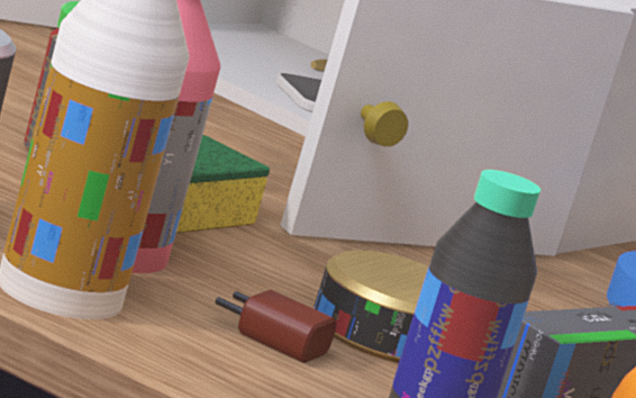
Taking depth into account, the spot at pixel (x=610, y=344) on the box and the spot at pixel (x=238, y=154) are 0.29 m apart.
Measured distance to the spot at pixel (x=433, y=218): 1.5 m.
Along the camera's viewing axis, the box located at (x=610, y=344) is 1.27 m out.
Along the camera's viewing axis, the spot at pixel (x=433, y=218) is 1.5 m out.
